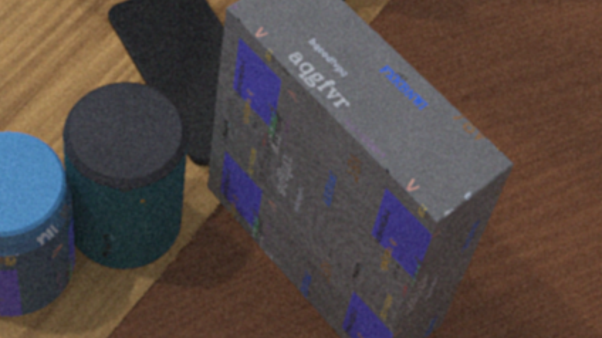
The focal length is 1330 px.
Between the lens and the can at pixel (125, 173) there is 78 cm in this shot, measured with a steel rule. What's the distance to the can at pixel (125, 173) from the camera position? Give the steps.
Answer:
Distance from the camera = 78.0 cm (given)
No estimate is needed, so the answer is 78.0 cm.
